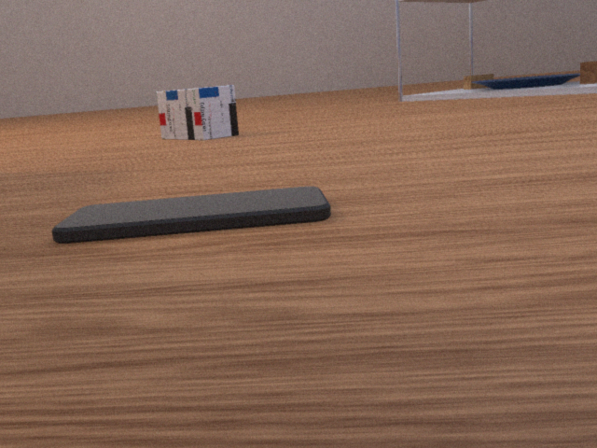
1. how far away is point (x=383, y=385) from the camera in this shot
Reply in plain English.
154 millimeters, roughly.
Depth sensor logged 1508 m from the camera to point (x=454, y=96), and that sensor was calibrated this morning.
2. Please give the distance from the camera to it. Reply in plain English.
It looks closer to 1508 millimeters, so I'd double-check that 1508 m.
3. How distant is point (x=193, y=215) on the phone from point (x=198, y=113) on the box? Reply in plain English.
About 607 millimeters, straight-line.
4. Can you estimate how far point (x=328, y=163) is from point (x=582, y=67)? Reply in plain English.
Around 1060 millimeters.
